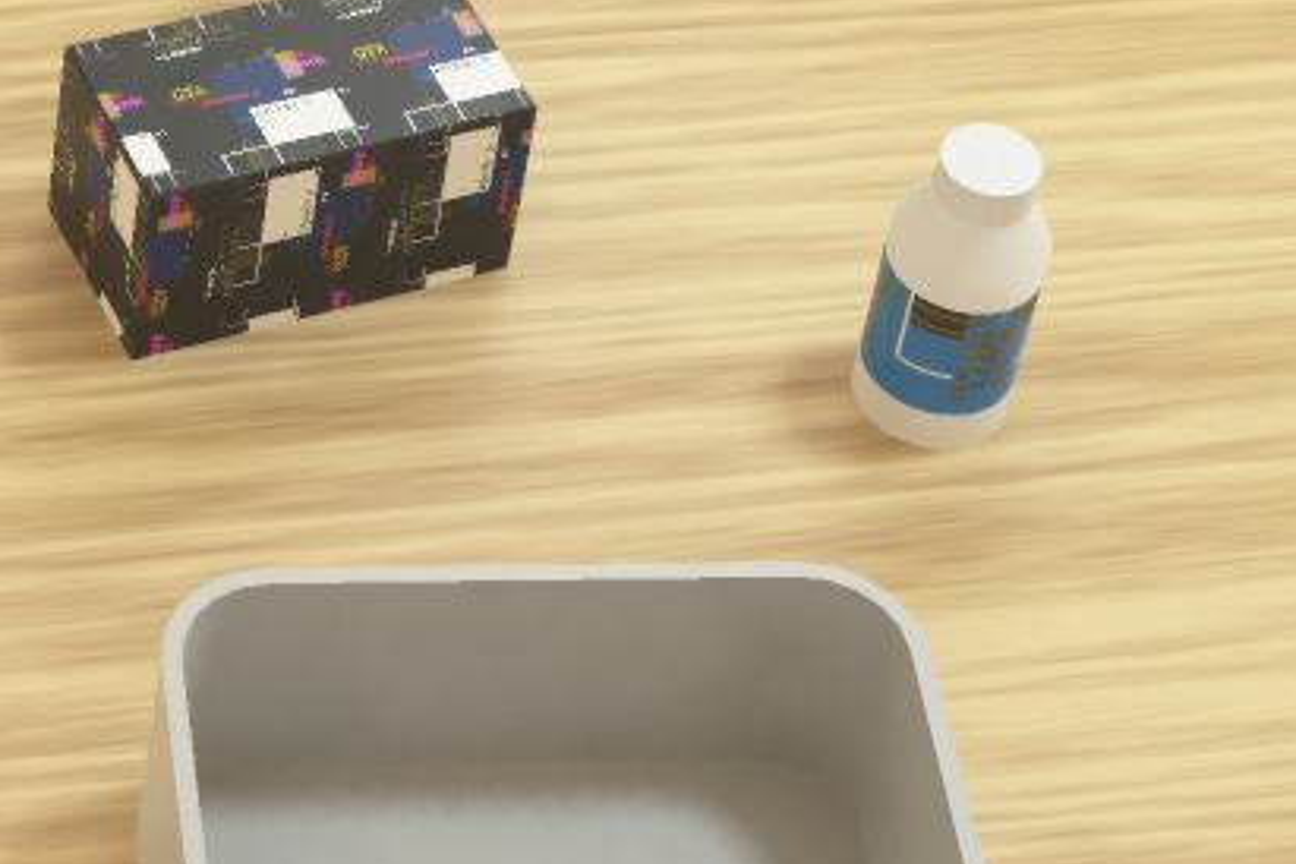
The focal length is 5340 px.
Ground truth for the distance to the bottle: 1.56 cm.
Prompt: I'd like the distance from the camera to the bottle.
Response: I think there's been a mix-up: it looks like 1.56 m, not 1.56 cm.

